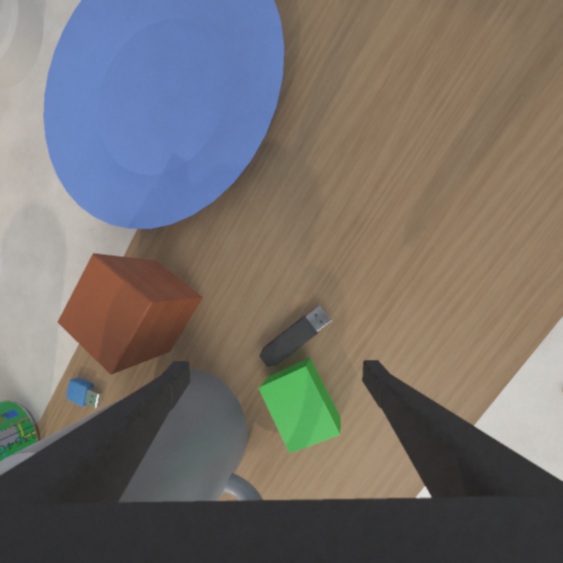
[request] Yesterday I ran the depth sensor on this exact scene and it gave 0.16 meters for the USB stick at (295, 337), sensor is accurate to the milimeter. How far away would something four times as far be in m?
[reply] 0.64
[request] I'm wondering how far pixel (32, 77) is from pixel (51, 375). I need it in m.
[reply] 0.284
